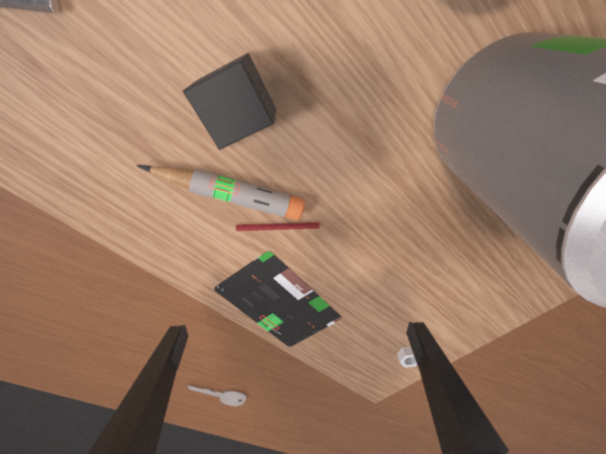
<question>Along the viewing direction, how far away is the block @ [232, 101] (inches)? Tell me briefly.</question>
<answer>5.6 in or so.</answer>
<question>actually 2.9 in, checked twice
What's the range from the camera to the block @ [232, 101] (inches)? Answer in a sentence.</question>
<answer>It's 2.9 in.</answer>
